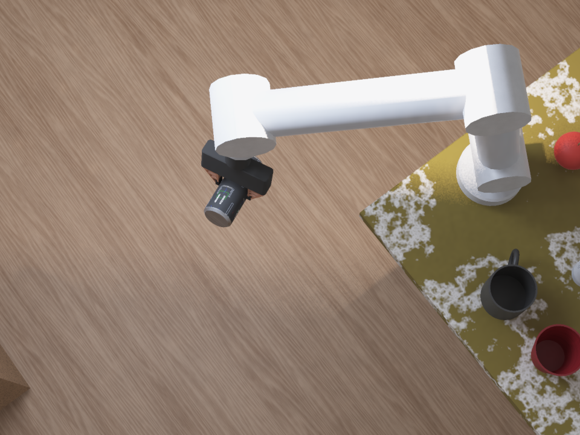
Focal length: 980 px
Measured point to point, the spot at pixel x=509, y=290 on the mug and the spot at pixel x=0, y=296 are 1.3 m apart.
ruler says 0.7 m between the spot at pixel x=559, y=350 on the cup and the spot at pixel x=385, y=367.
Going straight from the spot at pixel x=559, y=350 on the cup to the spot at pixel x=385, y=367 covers 0.7 m.
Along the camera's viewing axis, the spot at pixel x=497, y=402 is 2.3 m out.
